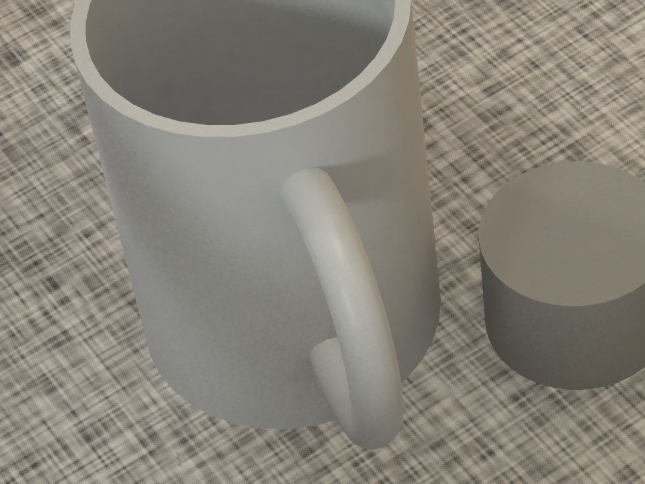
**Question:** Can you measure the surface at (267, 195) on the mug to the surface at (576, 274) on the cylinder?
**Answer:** approximately 7.4 centimetres

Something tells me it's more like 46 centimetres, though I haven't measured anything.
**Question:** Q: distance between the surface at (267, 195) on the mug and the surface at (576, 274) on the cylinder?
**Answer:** approximately 7.4 centimetres

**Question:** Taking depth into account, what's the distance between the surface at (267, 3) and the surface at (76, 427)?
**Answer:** approximately 9.9 centimetres

